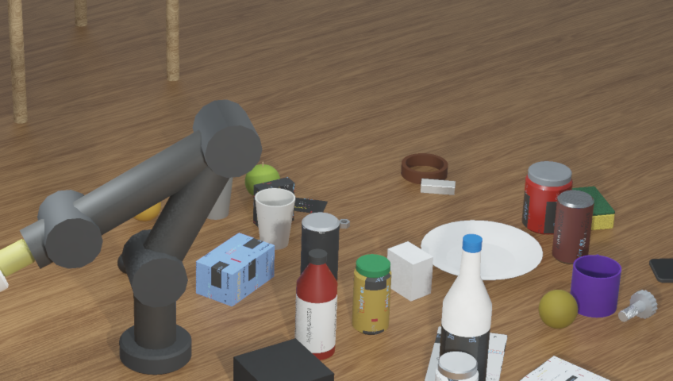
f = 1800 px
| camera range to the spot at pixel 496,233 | 3.34 m. |
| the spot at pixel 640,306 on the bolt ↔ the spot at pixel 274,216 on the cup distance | 0.67 m. |
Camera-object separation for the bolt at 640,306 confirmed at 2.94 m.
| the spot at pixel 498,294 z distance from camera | 3.02 m. |
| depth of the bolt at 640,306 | 2.94 m. |
